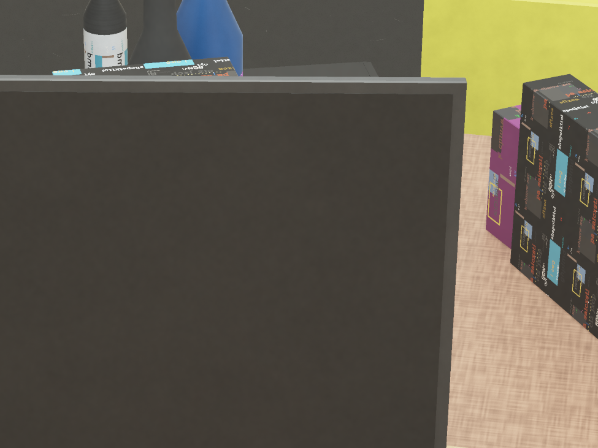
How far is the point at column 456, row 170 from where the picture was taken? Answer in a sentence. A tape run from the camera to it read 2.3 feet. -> The point at column 456, row 170 has a depth from the camera of 2.3 feet.
